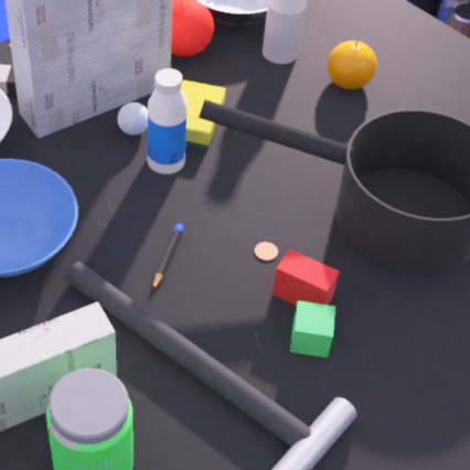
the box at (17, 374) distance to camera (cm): 88
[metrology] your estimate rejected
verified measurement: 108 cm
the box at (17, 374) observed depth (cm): 108
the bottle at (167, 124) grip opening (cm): 5
